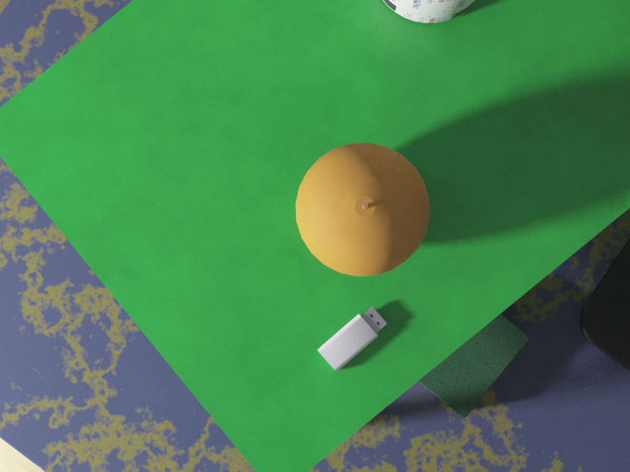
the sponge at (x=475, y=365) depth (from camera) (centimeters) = 102
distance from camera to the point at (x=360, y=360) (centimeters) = 75.7
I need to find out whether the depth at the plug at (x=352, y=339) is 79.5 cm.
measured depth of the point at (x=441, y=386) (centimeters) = 101.9
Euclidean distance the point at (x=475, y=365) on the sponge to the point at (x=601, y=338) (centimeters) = 11.7
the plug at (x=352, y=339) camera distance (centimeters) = 74.9
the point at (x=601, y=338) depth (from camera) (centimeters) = 104.7
